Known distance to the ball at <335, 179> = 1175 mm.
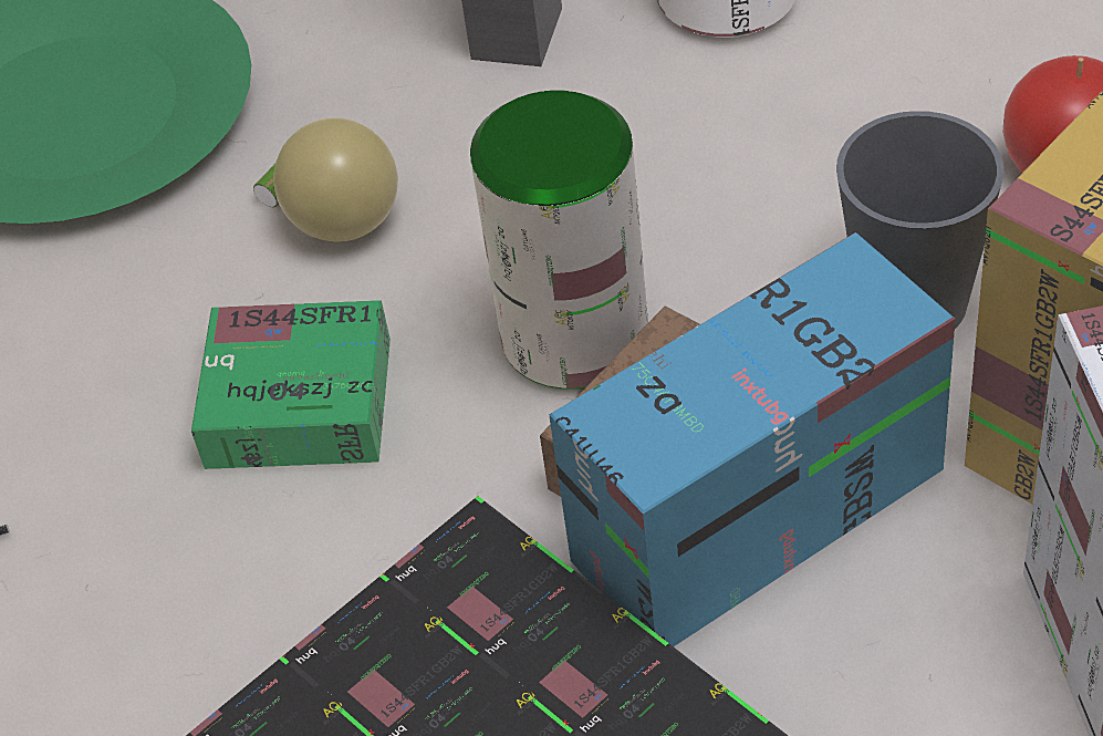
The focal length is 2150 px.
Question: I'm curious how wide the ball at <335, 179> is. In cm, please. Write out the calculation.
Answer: Distance from the camera = 117.5 cm (given)
Opposite edges: (292, 136), (380, 224)
Span in the image = √((380 − 292)² + (224 − 136)²) = 124 px
Physical span = distance from the camera × span in the image ÷ focal length = 117.5 × 124 ÷ 2150 = 6.8 cm
